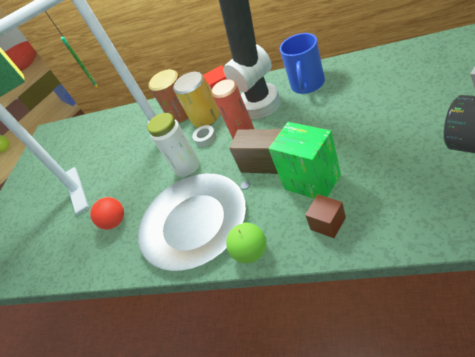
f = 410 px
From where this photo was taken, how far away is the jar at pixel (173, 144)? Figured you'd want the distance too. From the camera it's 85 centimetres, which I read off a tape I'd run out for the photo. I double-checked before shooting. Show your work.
Distance from the camera ≈ 85.0 cm (given)
No estimate is needed, so the answer is 85.0 cm.
